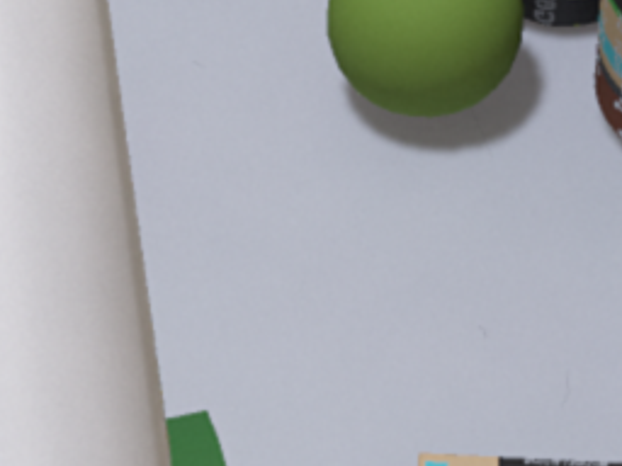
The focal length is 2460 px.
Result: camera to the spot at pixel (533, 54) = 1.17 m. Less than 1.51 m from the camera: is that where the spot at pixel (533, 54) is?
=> yes
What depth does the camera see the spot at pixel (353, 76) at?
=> 1.11 m
